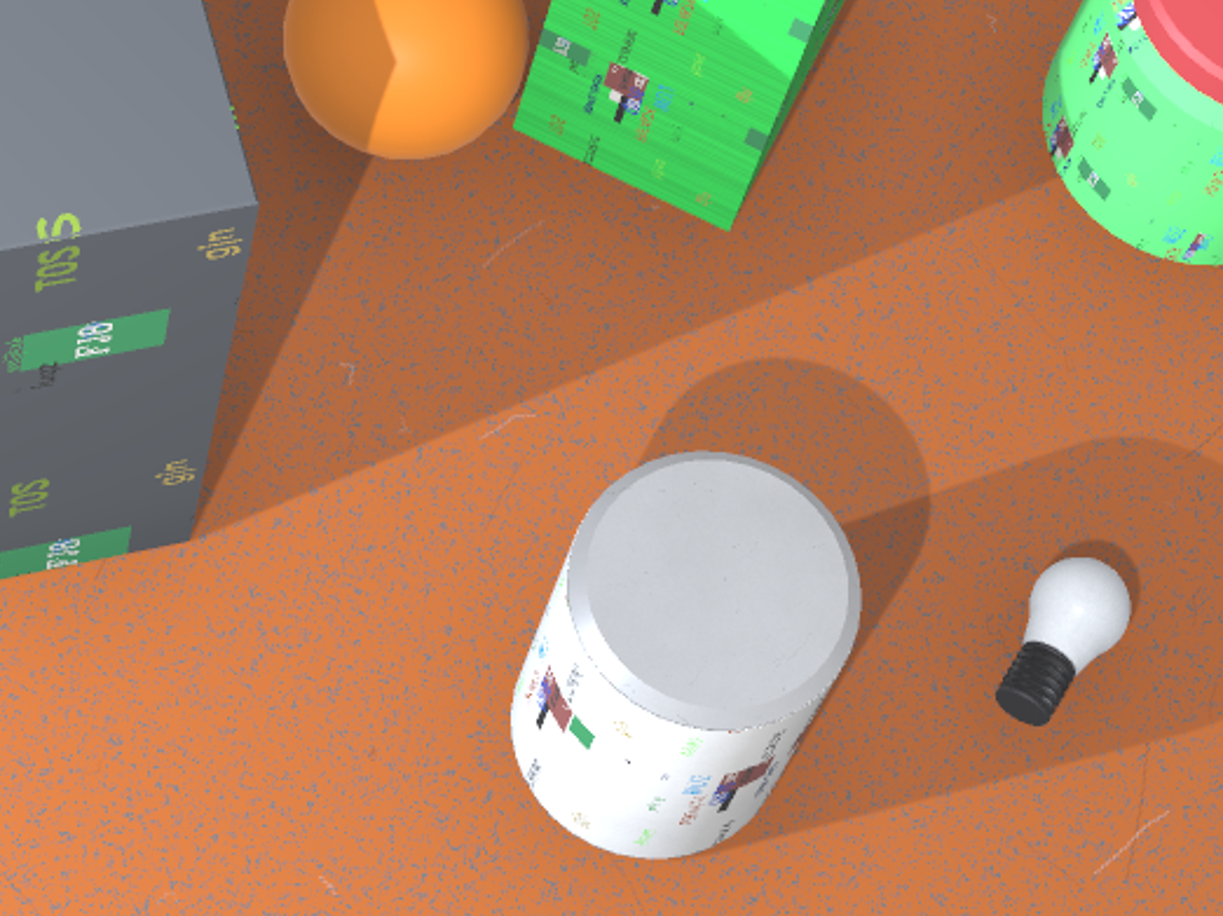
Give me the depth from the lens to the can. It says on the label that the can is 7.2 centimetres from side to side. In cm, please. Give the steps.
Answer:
Physical span: about 7.2 cm (given)
Opposite edges: (557, 584), (807, 727)
Span in the image = sqrt((807 - 557)^2 + (727 - 584)^2) = 288 px
Focal length: about 4730 px
Distance from the camera = focal length * physical span / span in the image = 4730 * 7.2 / 288 = 118.2 cm
